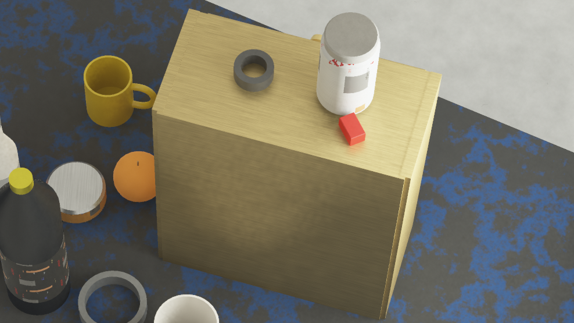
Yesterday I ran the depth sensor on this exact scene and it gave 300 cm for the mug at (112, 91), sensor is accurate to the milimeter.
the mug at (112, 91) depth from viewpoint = 300 cm
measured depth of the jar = 241 cm
